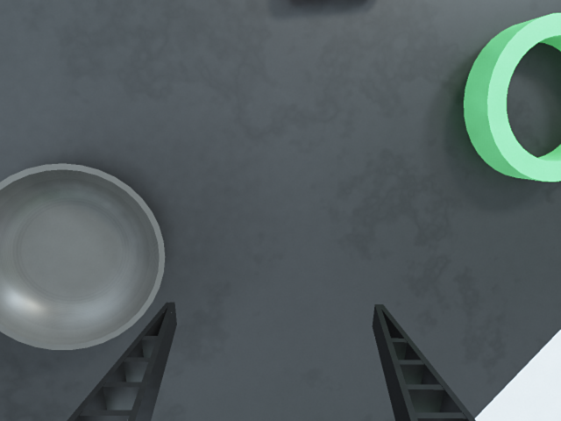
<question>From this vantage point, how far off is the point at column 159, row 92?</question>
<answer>The z-distance from the camera to the point at column 159, row 92 is 271 millimetres.</answer>
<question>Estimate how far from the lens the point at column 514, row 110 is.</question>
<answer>Along the camera's viewing axis, the point at column 514, row 110 is 324 millimetres out.</answer>
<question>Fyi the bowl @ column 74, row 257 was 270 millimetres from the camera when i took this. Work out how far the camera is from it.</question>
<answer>In camera coordinates, the bowl @ column 74, row 257 has a depth of 270 millimetres.</answer>
